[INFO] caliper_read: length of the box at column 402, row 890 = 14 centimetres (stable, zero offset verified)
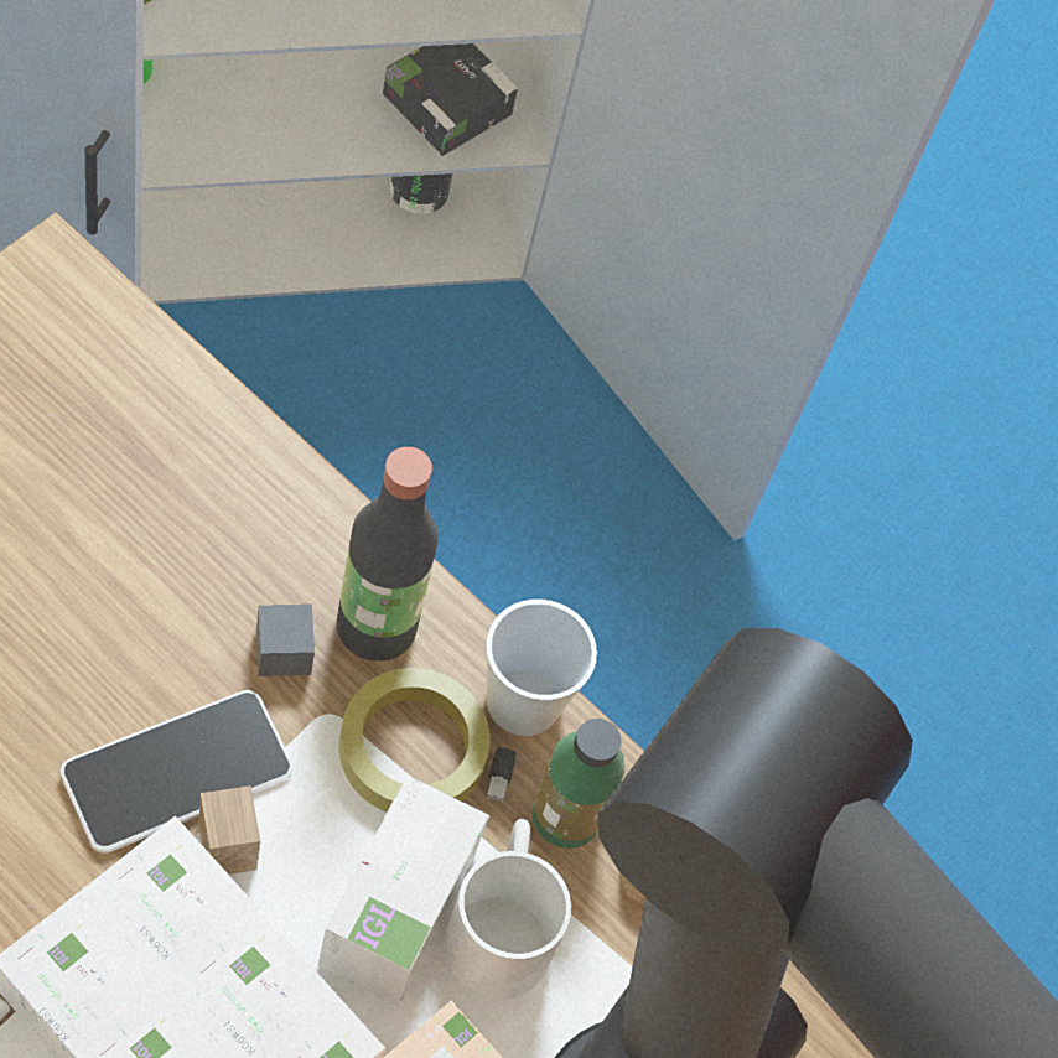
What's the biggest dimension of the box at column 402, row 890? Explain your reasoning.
True span: about 14.0 cm (your figure)
So the length is 14.0 cm.
